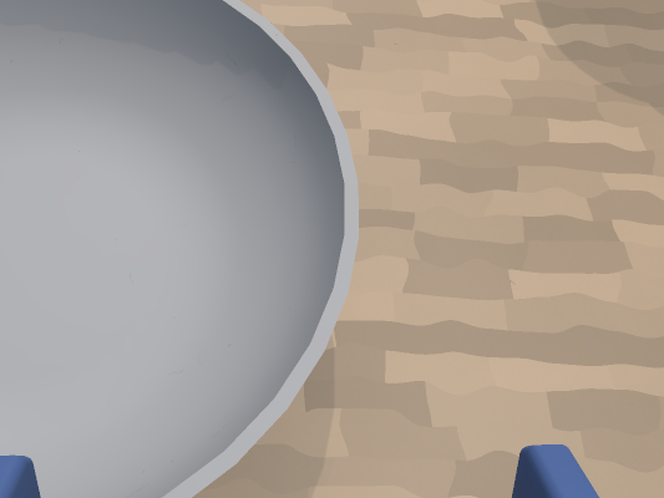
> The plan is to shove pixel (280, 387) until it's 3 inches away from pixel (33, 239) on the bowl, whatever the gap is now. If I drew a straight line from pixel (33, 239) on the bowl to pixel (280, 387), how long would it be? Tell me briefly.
About 3.2 inches apart.
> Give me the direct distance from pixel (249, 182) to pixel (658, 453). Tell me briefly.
Estimated: 4.5 inches.
